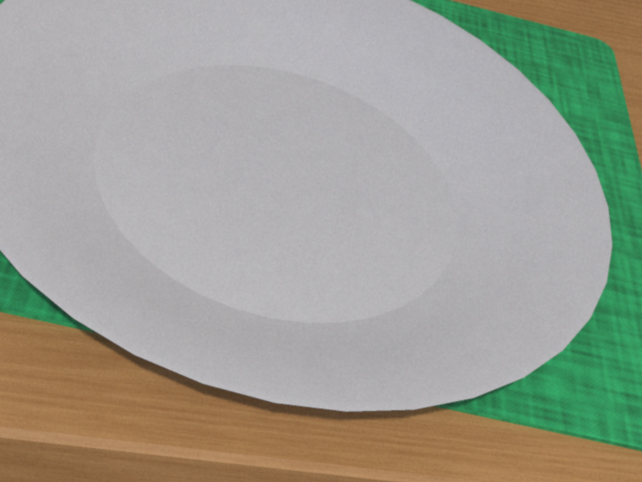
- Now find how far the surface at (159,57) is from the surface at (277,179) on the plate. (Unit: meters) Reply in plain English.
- The distance from the surface at (277,179) on the plate to the surface at (159,57) is 0.068 meters.
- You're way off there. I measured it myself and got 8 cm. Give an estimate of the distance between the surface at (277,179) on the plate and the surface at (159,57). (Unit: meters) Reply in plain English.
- A string stretched from the surface at (277,179) on the plate to the surface at (159,57) would measure 0.08 meters.
